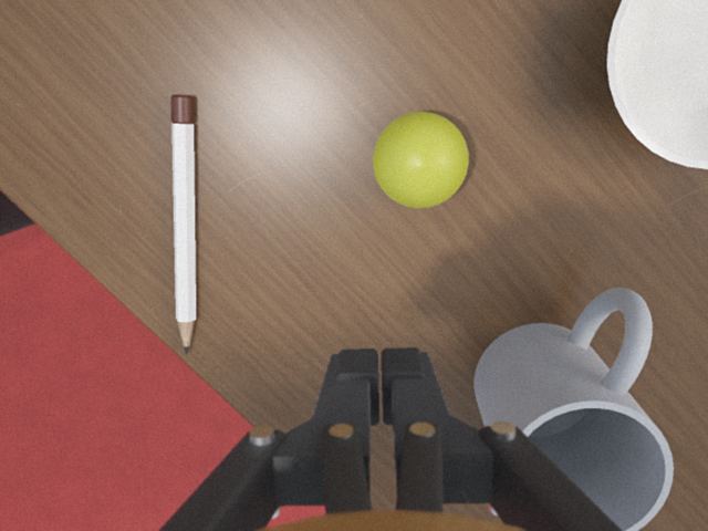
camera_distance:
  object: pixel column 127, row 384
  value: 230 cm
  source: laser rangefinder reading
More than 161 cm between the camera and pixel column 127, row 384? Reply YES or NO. YES
